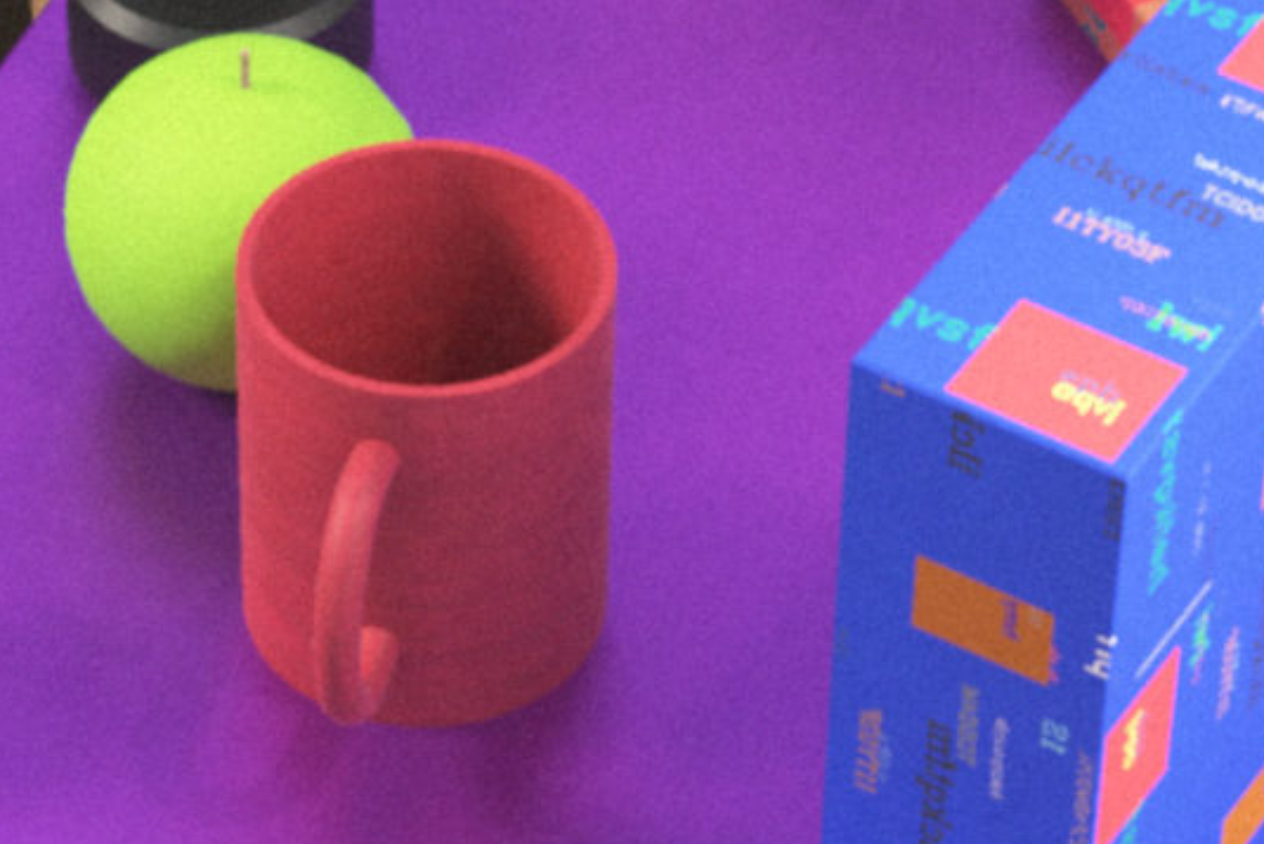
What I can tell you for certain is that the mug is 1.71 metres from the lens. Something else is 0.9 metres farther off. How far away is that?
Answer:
2.61 metres
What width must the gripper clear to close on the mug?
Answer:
0.1 metres
